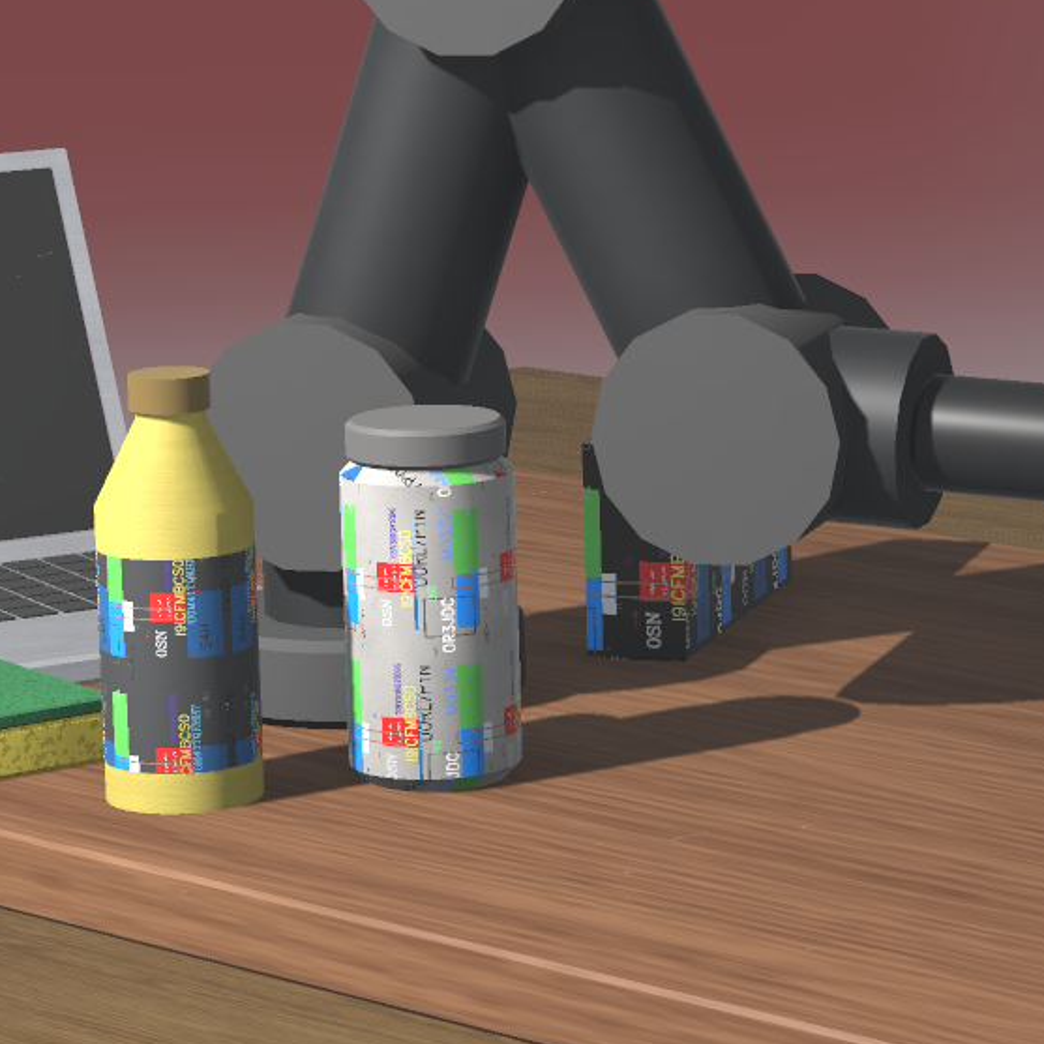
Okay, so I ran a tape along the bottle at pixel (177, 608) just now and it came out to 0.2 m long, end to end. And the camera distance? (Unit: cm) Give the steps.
Actual size = 20.0 cm (given)
Edge pixels: (168, 366), (185, 812)
Size in pixels = √((185 - 168)² + (812 - 366)²) = 446 px
Focal length ≈ 5720 px
Distance = focal length × actual size / size in pixels = 5720 × 20.0 / 446 = 256.5 cm
